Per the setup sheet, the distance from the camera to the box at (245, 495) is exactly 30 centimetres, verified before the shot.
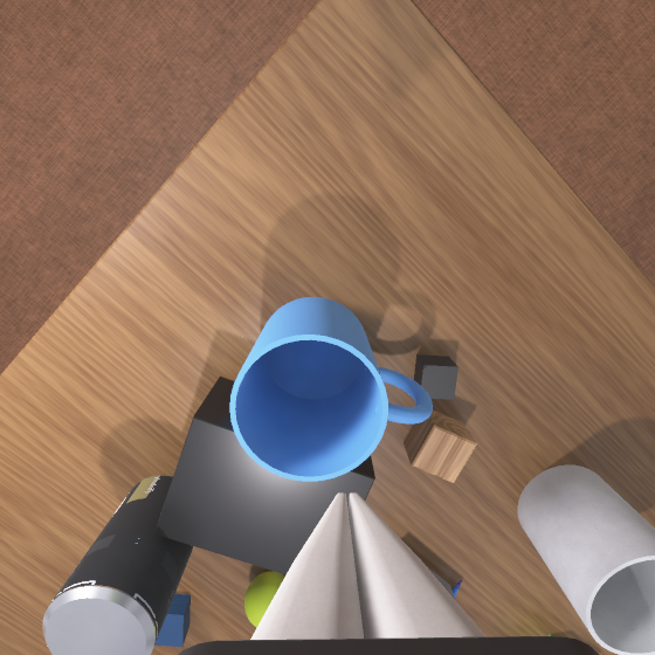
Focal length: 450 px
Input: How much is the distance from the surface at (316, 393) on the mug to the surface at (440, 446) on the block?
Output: Straight line: 10.4 centimetres.
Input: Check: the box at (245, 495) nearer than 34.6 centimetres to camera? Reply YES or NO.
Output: YES.
